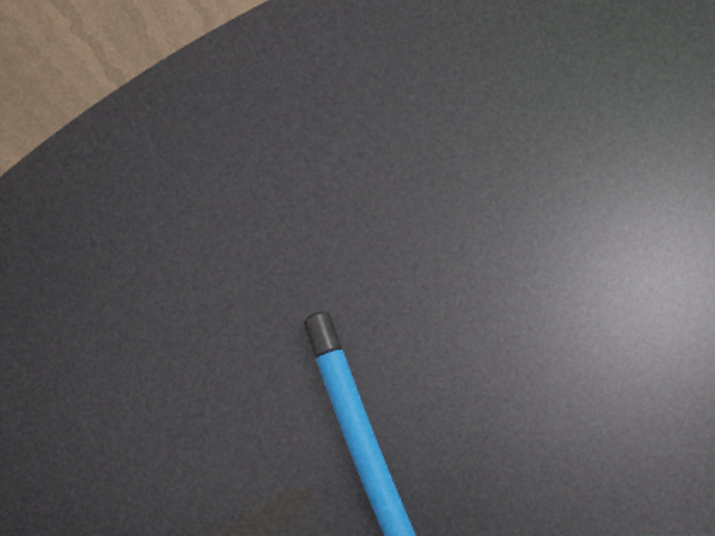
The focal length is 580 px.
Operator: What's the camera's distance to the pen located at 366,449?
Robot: The pen located at 366,449 has a depth from the camera of 161 millimeters.
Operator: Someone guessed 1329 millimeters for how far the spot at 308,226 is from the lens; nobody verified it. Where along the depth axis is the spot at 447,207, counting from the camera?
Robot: The camera sees the spot at 447,207 at a depth of 187 millimeters.
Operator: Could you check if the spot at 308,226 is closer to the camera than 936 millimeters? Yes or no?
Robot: yes
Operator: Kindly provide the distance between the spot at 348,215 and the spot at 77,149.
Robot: Straight-line distance, the spot at 348,215 to the spot at 77,149: 117 millimeters.
